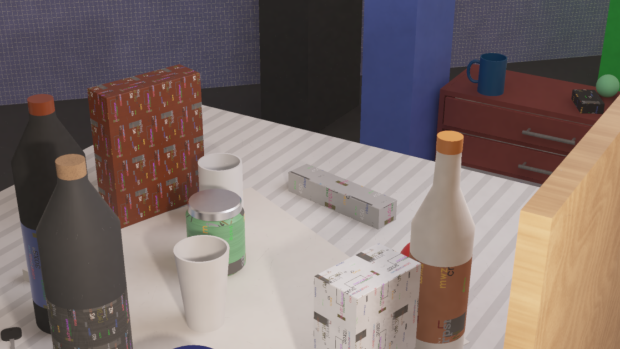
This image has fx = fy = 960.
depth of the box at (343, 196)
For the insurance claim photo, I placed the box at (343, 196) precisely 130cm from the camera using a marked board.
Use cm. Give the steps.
Distance from the camera ≈ 130.0 cm (given)
There's nothing to calculate: the depth is 130.0 cm.
